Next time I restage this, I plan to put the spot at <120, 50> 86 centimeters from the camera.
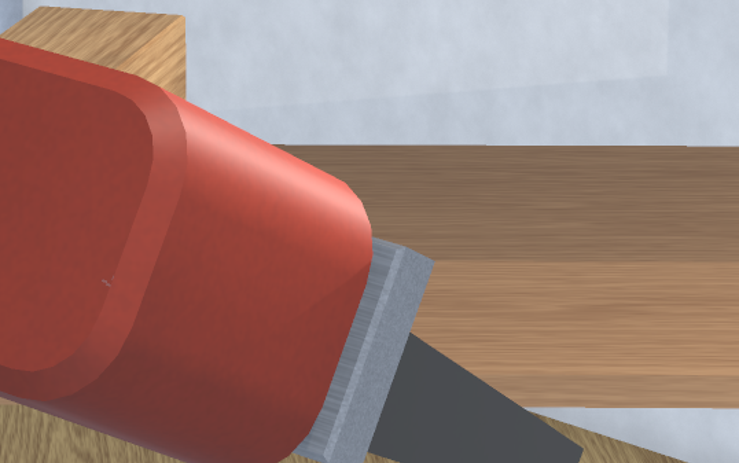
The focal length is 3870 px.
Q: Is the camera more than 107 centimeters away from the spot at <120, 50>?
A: yes
